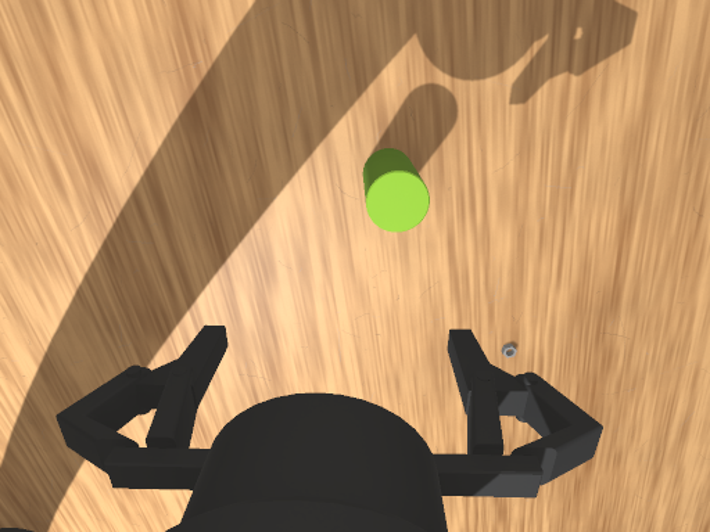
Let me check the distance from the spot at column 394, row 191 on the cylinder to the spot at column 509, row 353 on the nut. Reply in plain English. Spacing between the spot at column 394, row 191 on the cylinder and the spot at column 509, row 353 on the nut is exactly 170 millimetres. According to the information above, 170 millimetres.
